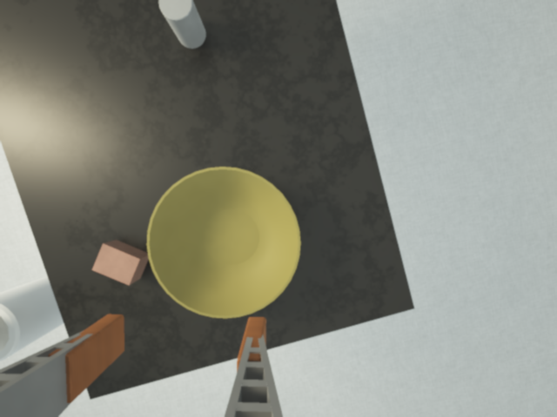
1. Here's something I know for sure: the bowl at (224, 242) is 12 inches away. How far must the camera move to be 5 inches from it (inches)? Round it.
7
